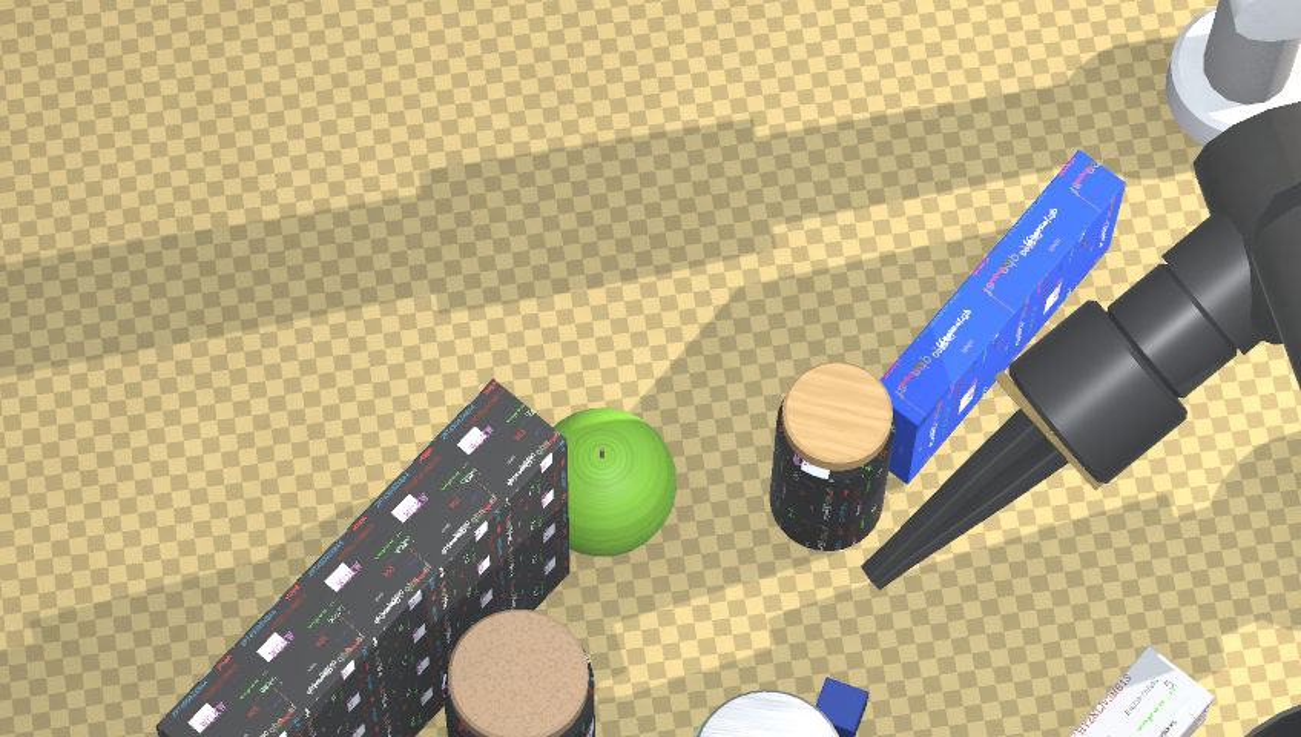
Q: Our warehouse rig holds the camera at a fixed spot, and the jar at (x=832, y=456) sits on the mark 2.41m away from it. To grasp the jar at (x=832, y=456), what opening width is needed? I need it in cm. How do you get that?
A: Distance ~ 241.0 cm, as given
Edges: (773, 447), (889, 465)
Size in pixels = sqrt((889 - 773)**2 + (465 - 447)**2) = 117 px
Focal length ~ 4250 px
True size = distance * size in pixels / focal length = 241.0 * 117 / 4250 = 6.6 cm
